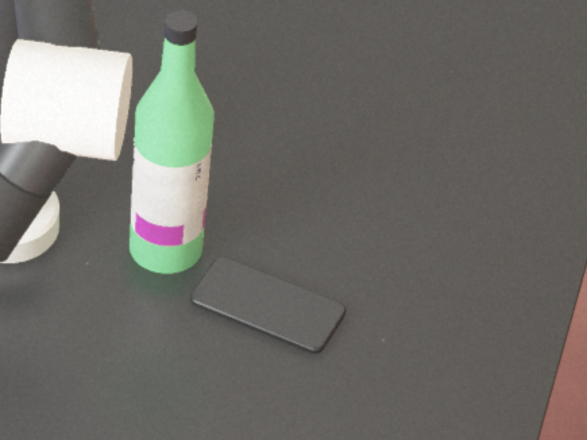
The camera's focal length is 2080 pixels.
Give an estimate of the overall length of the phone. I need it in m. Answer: 0.15 metres
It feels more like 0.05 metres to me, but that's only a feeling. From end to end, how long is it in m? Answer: 0.15 metres
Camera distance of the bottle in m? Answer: 2.02 metres
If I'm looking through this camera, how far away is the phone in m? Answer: 2.11 metres
